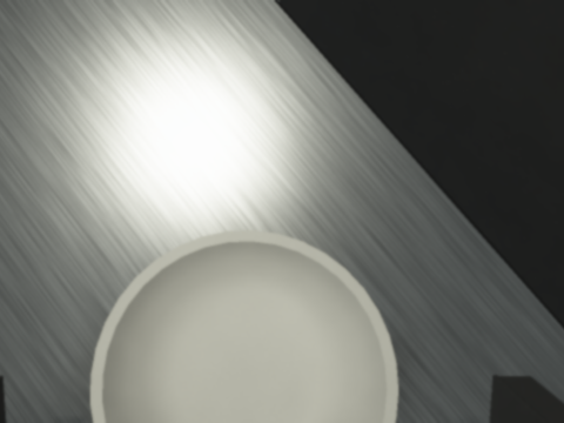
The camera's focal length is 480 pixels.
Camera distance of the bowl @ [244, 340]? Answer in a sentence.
Seen from the camera, the bowl @ [244, 340] lies at a depth of 14 centimetres.

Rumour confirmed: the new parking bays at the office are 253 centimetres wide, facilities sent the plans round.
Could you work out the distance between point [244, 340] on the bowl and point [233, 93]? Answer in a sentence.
From point [244, 340] on the bowl to point [233, 93] it is 8 centimetres.

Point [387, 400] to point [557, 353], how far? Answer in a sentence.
In the real scene, point [387, 400] and point [557, 353] are separated by 6 centimetres, point to point.

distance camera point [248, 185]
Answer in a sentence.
Measured from the camera, point [248, 185] is 15 centimetres away.

